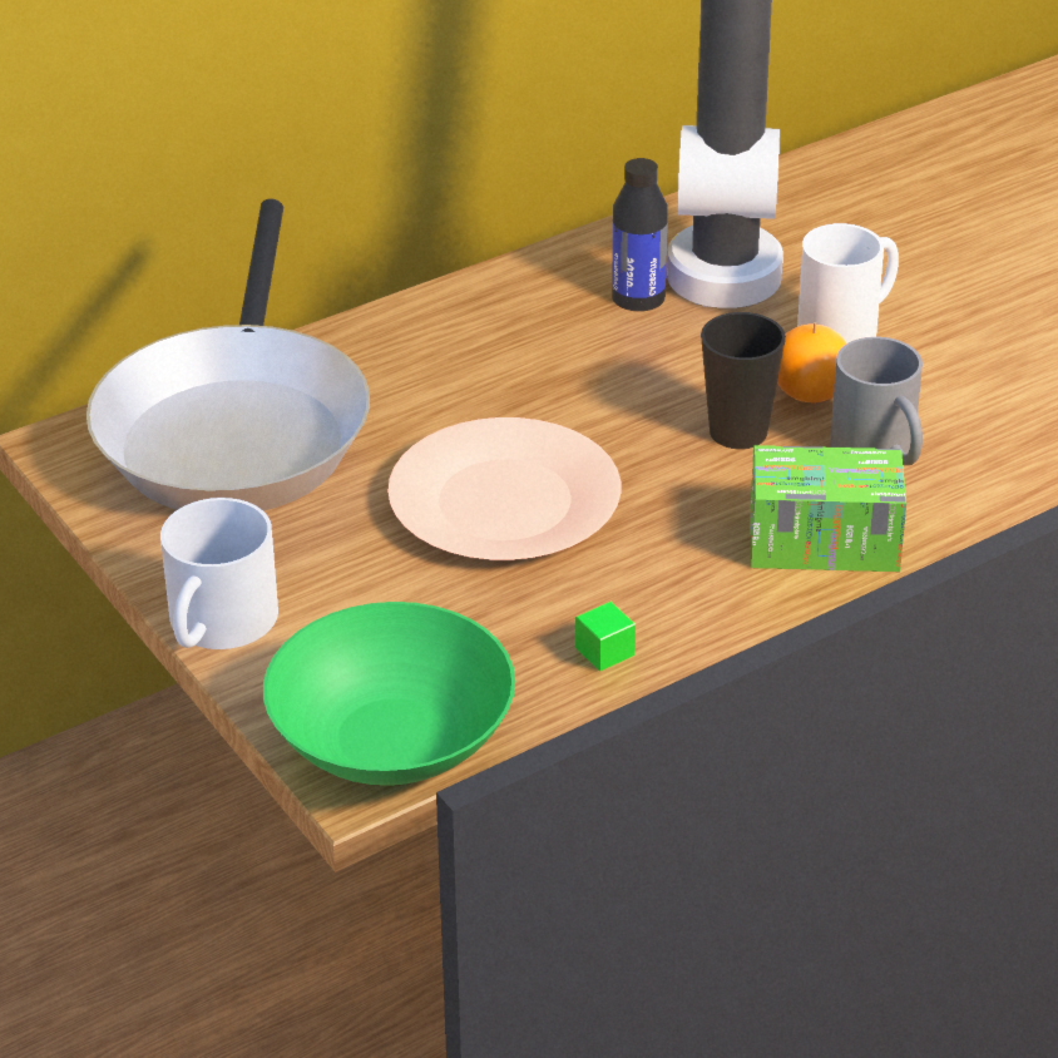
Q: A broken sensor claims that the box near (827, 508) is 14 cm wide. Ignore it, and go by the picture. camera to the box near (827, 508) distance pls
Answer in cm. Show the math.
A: True size ≈ 12.2 cm
Edges: (751, 506), (905, 510)
Apparent size = √((905 − 751)² + (510 − 506)²) = 154 px
Focal length ≈ 2680 px
Distance = focal length × true size ÷ apparent size = 2680 × 12.2 ÷ 154 = 212.3 cm
